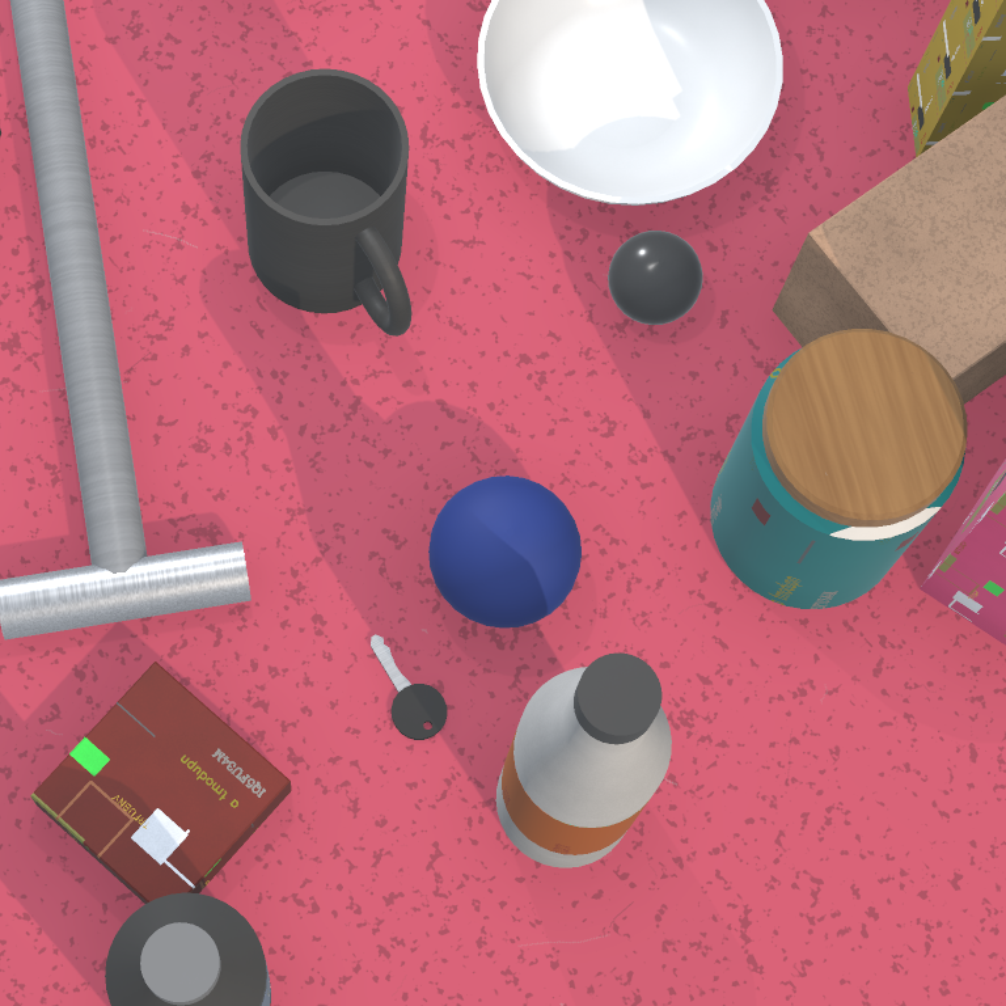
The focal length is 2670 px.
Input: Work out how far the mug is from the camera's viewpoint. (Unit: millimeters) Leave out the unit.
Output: 1246
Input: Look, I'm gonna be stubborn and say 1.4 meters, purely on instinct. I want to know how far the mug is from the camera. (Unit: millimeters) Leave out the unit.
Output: 1246
